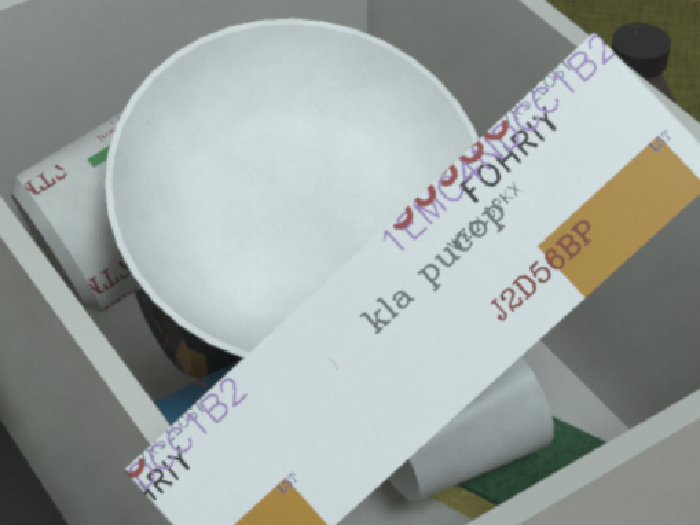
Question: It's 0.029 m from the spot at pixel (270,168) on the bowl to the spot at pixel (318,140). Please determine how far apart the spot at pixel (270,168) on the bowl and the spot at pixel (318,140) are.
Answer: Straight line: 0.029 m.

